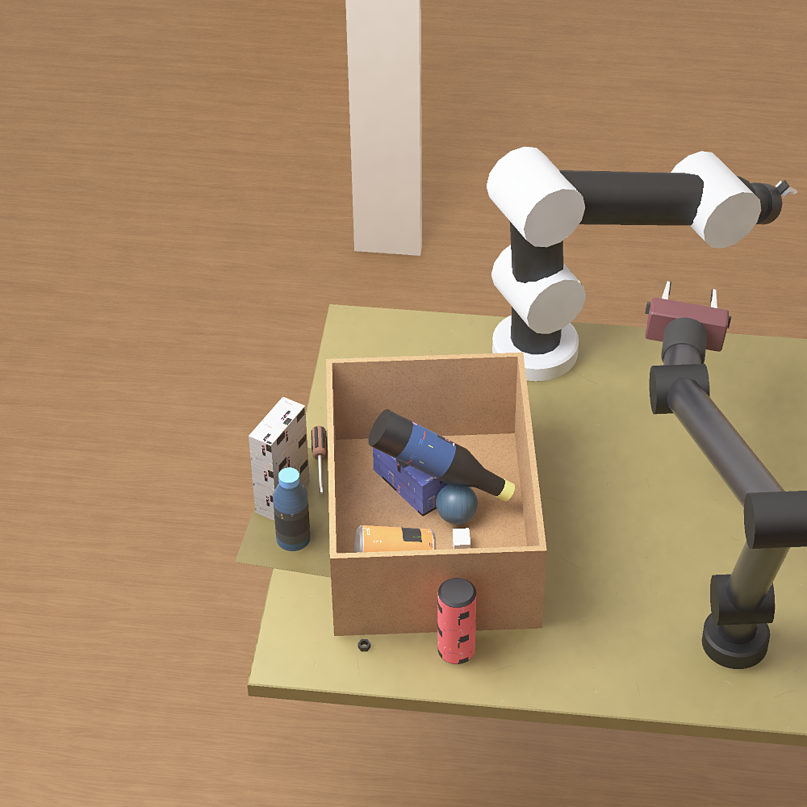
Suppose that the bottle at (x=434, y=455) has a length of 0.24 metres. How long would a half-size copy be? 0.12 metres
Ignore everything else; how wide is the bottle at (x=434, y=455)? 0.06 metres
